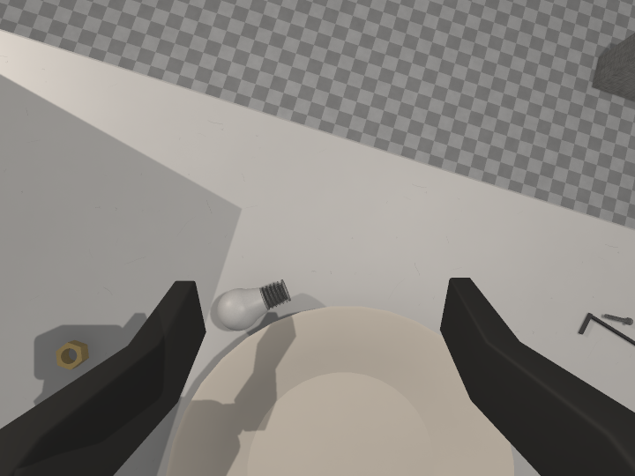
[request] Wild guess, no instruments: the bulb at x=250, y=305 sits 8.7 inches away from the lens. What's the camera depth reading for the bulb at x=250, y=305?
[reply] 9.2 inches
